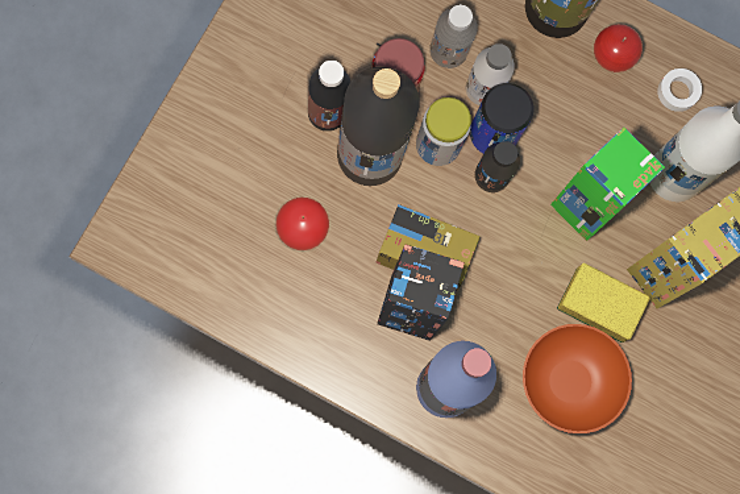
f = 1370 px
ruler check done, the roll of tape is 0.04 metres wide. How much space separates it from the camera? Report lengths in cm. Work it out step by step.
Physical span = 4.0 cm (from the question)
Edge pixels: (664, 105), (694, 75)
Apparent span = √((694 − 664)² + (105 − 75)²) = 42 px
Depth = focal length × physical span / apparent span = 1370 × 4.0 / 42 = 130.5 cm
